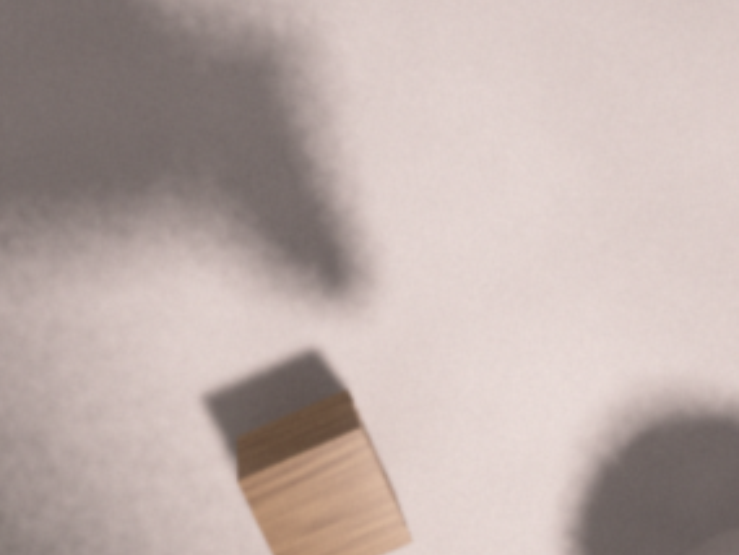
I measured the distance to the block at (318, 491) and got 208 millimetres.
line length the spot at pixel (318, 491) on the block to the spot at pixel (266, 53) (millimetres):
84
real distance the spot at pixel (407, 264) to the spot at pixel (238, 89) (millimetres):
48
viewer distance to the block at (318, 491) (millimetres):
208
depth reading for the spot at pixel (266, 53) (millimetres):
216
